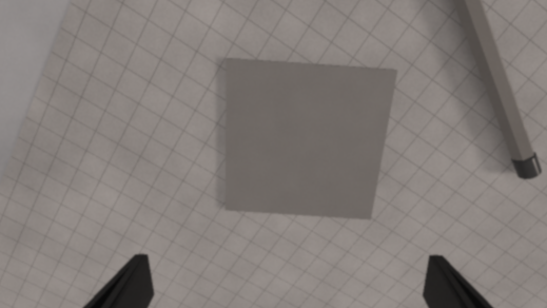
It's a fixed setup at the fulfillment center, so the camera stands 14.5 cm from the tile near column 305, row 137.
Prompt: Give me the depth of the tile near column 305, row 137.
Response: 14.5 cm.

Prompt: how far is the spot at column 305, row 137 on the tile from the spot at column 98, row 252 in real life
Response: 11.1 cm.

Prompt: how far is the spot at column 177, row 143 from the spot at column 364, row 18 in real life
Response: 8.6 cm.

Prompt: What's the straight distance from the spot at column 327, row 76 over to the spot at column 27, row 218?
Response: 14.5 cm.

